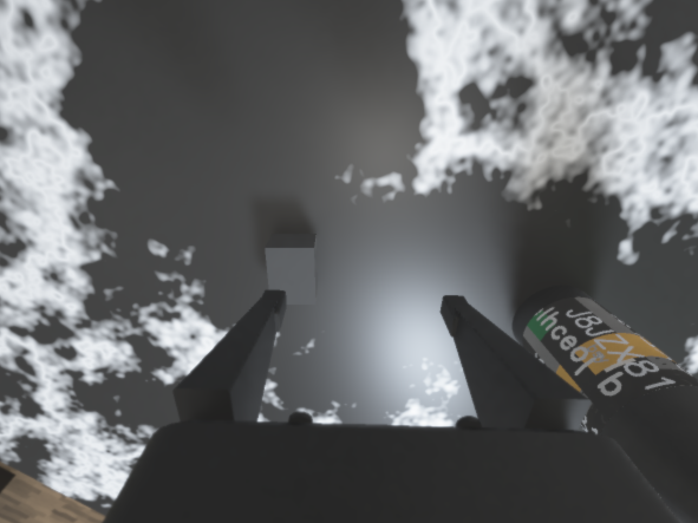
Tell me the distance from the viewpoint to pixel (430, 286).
220 mm
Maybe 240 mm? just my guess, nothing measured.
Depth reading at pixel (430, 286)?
220 mm
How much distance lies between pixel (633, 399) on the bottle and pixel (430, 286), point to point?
109 mm
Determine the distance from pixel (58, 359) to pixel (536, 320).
318 mm
